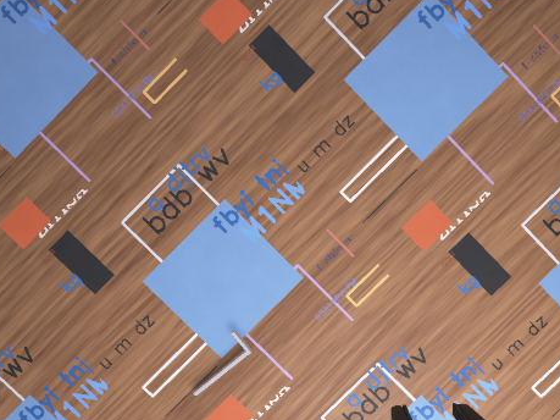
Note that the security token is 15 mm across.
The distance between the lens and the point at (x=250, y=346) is 261 mm.
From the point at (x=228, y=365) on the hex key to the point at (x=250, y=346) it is 20 mm.
